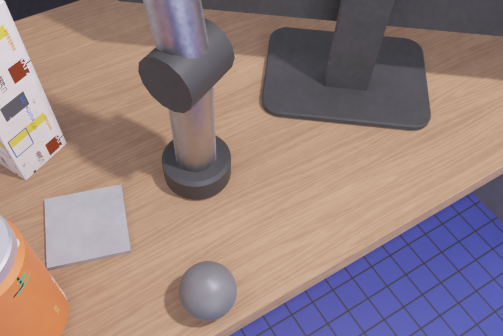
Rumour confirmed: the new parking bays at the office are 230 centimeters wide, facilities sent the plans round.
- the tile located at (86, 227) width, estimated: 8.7 centimeters
